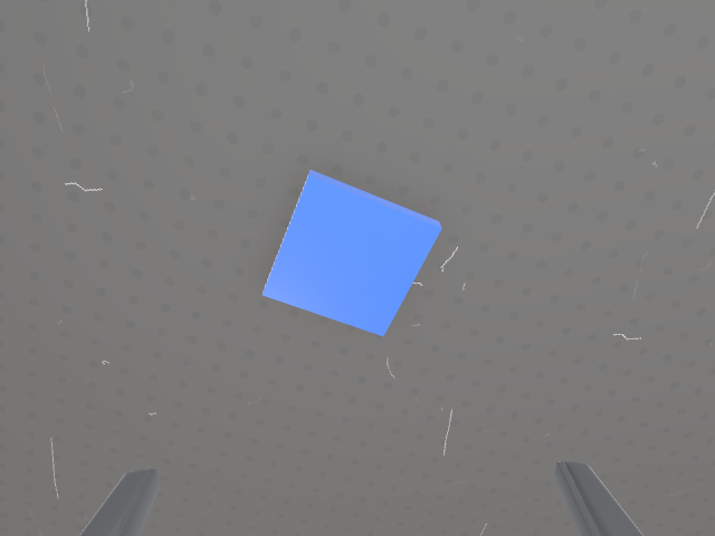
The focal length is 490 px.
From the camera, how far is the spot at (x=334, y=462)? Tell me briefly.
28.2 centimetres from the camera.
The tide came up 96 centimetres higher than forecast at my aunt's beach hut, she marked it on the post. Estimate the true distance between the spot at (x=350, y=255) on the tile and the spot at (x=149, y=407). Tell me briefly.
It's about 14.1 centimetres.
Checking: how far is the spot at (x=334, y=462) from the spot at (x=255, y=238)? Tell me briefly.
It comes to 14.4 centimetres.
